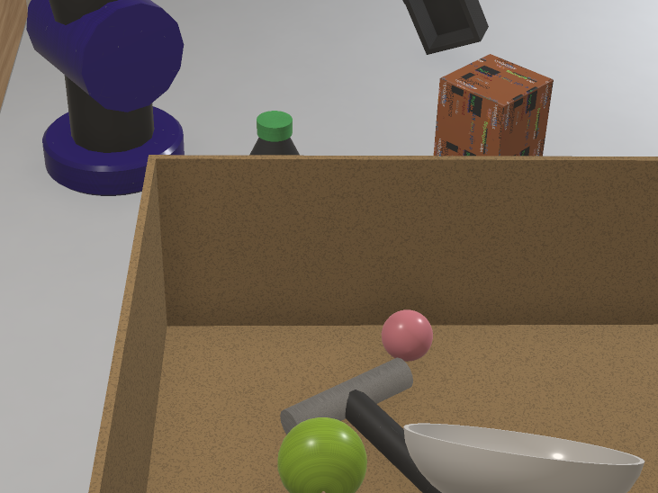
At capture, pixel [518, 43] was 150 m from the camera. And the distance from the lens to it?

It looks closer to 152.4 cm, so I'd double-check that 150 m.

